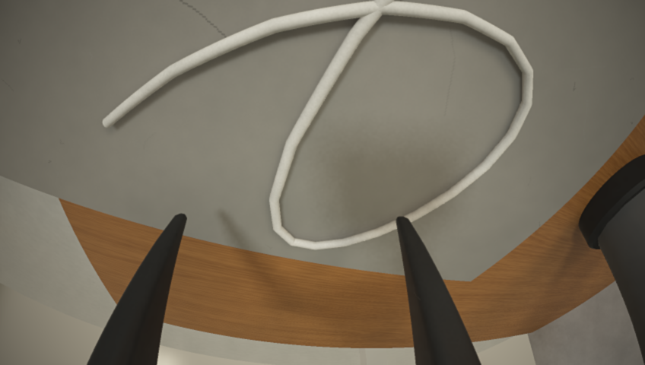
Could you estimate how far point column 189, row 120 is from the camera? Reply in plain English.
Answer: 10.5 cm, roughly.
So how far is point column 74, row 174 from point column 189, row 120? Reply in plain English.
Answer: Roughly 8.6 cm.
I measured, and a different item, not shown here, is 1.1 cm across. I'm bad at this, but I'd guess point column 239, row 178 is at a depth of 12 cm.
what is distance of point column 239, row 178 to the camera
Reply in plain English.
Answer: Roughly 12.8 cm from the viewpoint.
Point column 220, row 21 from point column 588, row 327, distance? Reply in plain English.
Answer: Estimated: 66.4 cm.
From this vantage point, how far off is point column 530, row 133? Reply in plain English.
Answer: 11.2 cm.
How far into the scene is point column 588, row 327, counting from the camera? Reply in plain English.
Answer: Maybe 34.7 cm.
